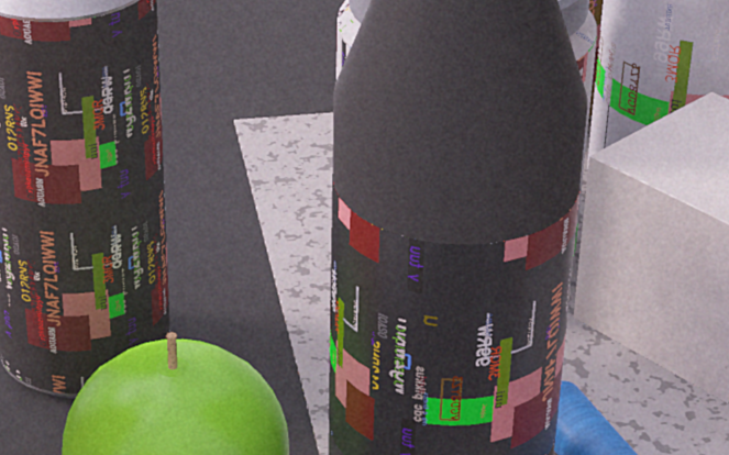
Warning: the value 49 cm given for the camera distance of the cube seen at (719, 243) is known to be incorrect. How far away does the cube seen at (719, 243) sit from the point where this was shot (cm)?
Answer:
Somewhere near 55.8 cm.
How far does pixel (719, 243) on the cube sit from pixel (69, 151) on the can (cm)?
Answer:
Estimated: 18.9 cm.
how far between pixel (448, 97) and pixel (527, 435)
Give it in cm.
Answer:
Close to 10.1 cm.
